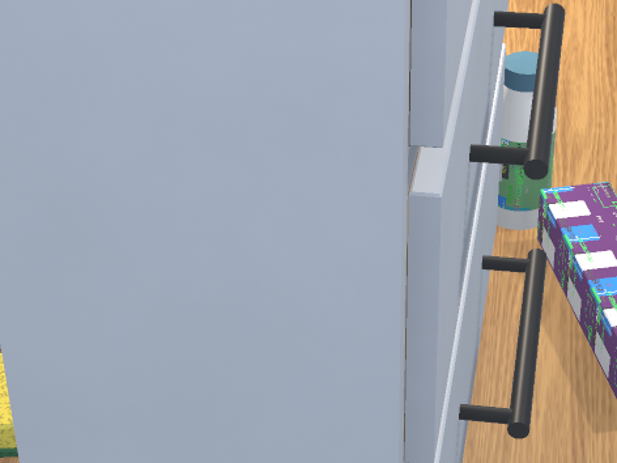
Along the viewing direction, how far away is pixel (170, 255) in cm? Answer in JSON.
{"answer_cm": 63}
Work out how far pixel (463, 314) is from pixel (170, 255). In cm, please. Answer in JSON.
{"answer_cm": 23.2}
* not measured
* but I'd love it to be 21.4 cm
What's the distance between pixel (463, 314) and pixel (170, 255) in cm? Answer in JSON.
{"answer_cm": 23.2}
